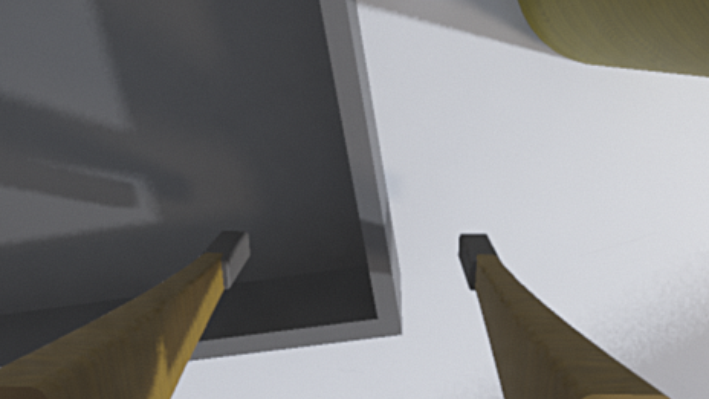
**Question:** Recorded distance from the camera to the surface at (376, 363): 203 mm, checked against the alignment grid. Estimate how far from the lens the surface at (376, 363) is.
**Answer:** Depth: 203 mm.

